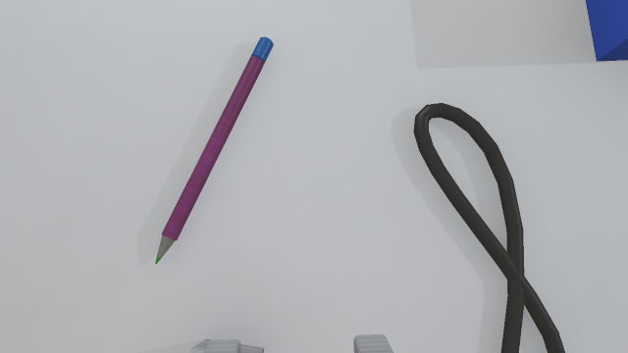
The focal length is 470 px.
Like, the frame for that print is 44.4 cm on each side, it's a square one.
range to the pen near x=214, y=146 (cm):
20.5
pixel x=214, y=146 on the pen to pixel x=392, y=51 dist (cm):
9.5
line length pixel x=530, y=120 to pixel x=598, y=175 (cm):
3.8
